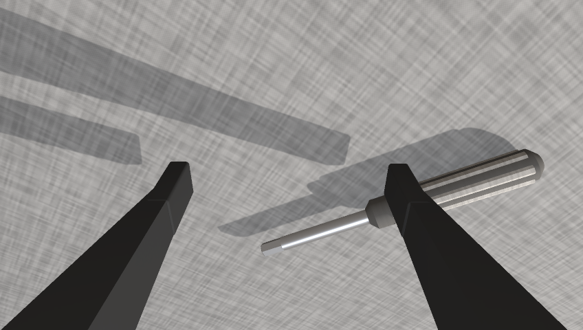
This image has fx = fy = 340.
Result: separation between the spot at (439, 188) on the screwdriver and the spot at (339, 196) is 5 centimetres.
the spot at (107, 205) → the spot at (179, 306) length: 9 centimetres
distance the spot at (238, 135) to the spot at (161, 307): 15 centimetres
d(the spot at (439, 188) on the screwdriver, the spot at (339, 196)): 5 centimetres
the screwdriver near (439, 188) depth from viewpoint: 17 centimetres
